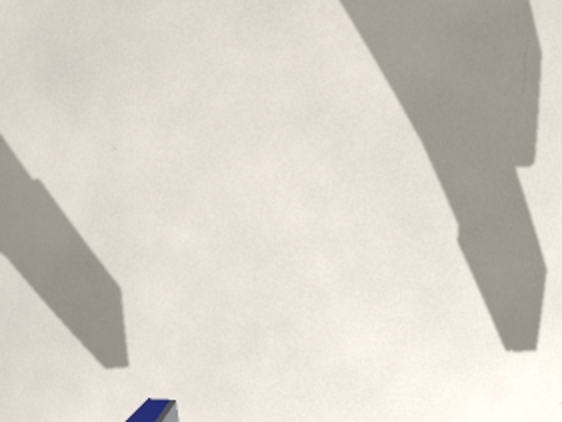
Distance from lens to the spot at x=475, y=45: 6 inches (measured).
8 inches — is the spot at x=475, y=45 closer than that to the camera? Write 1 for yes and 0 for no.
1

